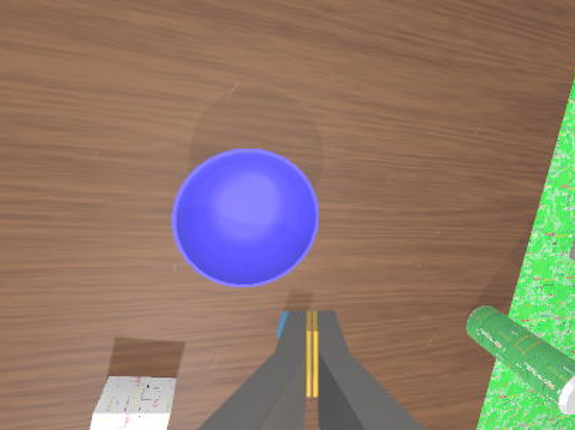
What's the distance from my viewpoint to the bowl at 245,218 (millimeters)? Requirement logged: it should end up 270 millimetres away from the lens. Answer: Depth: 312 millimetres.
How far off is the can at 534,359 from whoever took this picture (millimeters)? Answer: About 332 millimetres from the camera.
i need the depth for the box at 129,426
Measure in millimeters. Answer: The camera is 300 millimetres from the box at 129,426.
